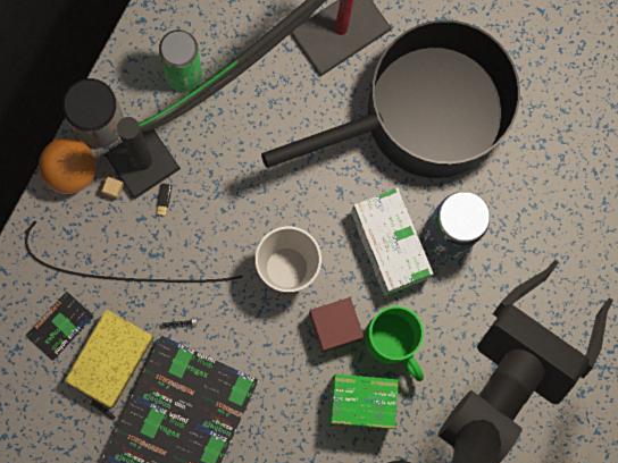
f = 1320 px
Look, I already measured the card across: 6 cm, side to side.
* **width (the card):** 6 cm
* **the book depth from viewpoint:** 211 cm
